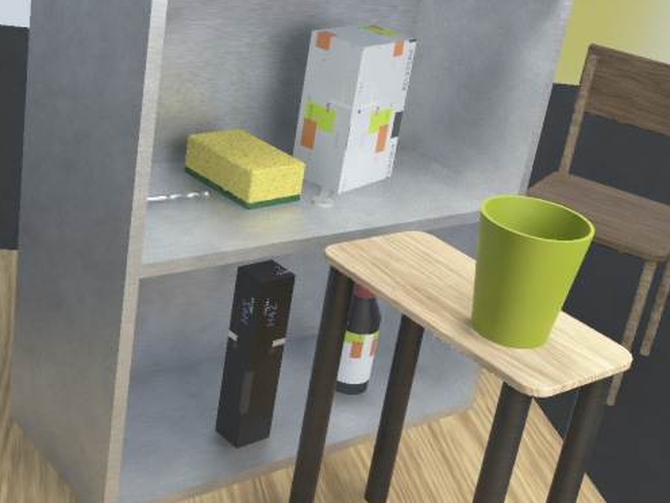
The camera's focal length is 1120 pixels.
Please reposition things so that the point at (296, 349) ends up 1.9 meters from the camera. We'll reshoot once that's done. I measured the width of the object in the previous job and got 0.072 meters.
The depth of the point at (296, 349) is 1.396 meters.
